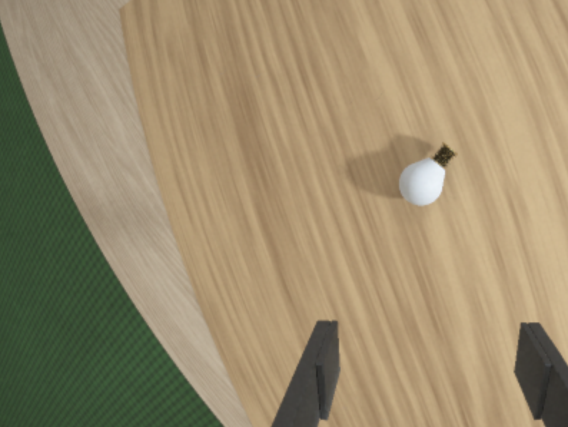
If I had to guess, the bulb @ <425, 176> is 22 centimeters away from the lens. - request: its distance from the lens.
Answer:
around 22.9 centimeters
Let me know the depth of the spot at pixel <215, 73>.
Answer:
around 31 centimeters
